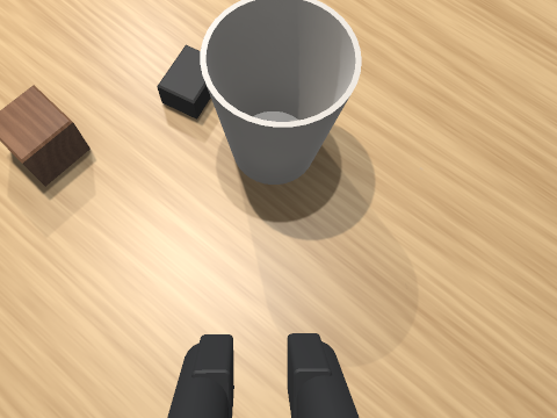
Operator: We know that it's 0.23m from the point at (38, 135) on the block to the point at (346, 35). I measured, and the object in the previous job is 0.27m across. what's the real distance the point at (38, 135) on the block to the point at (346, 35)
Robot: 0.23m.
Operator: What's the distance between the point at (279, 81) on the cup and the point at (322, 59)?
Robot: 0.05m.
